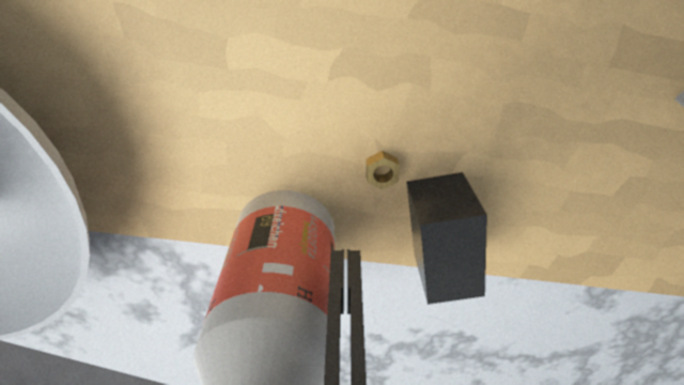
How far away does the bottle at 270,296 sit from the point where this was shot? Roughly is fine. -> 15 centimeters
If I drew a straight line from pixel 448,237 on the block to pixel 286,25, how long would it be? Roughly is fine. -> 12 centimeters
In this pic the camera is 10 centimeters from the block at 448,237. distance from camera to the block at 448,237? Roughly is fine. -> 10 centimeters
